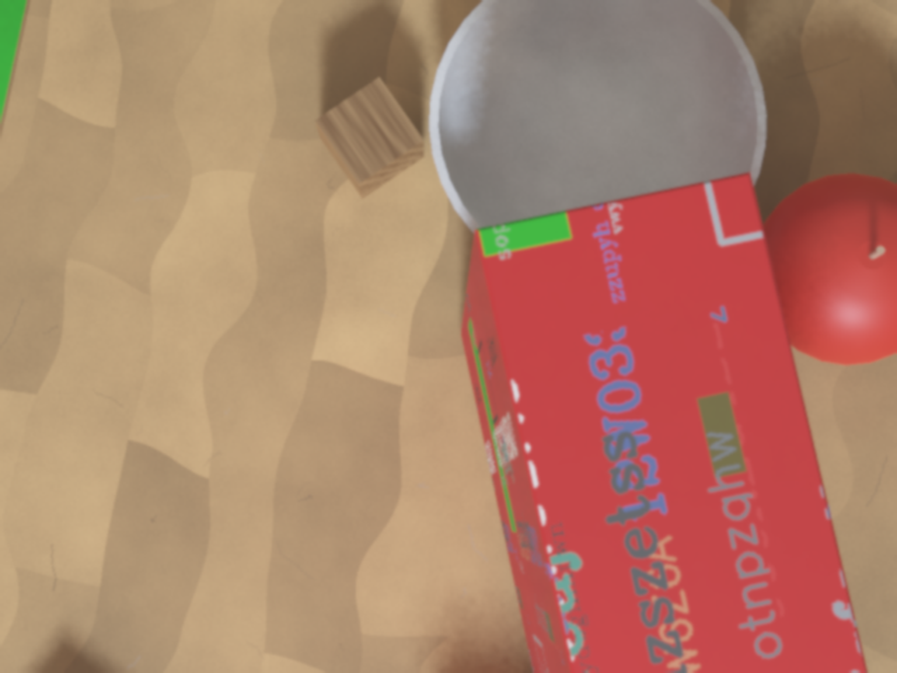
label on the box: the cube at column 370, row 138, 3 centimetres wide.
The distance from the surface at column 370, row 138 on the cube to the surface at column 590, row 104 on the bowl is 9 centimetres.
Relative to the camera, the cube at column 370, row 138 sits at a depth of 60 centimetres.
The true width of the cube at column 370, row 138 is 3 centimetres.
